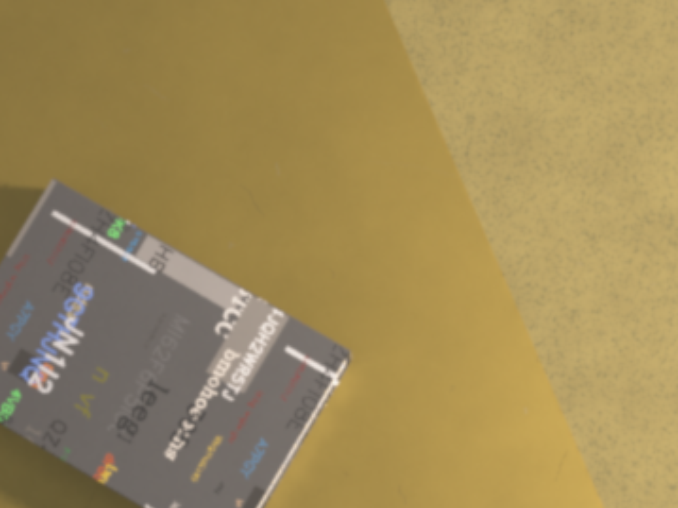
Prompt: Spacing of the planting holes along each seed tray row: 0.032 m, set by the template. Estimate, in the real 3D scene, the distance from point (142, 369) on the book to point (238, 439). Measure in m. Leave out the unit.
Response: 0.06

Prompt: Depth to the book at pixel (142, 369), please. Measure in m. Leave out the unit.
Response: 1.5

